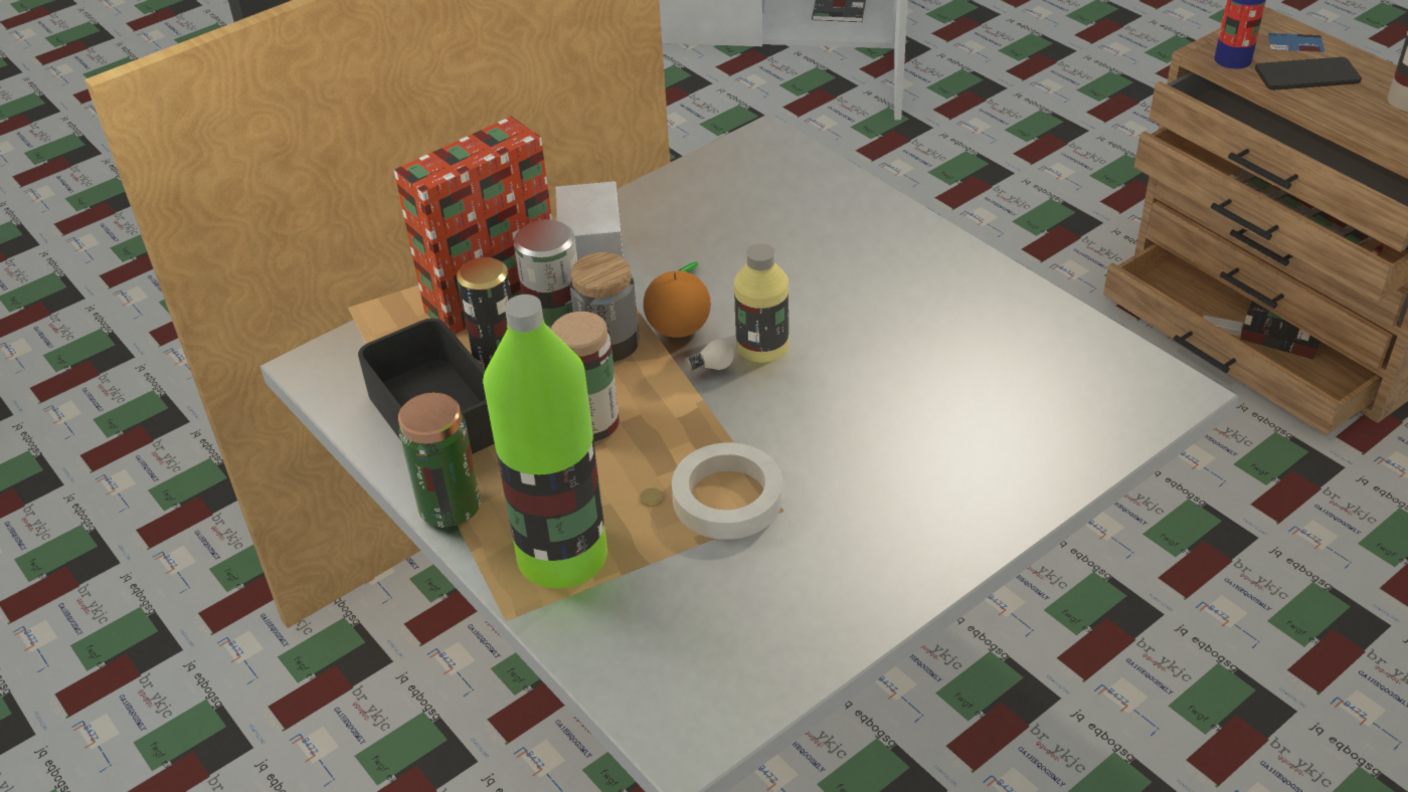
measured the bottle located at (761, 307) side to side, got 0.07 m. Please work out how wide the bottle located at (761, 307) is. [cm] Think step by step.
Real size ≈ 7.0 cm (given)
There's nothing to calculate: the width is 7.0 cm.
